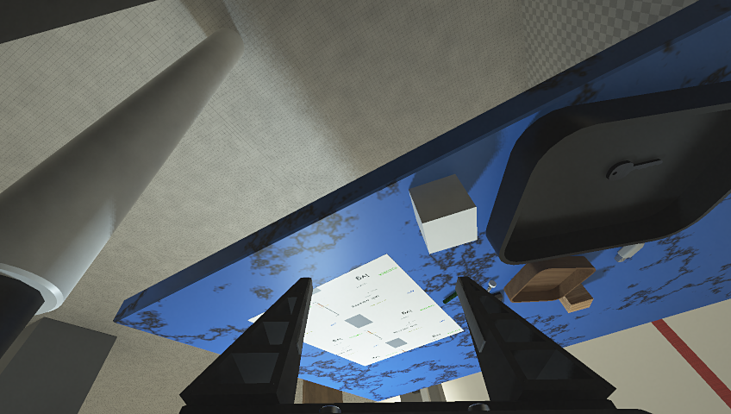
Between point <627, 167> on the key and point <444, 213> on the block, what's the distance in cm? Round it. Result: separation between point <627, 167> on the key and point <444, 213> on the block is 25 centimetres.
25
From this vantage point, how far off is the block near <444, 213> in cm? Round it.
27
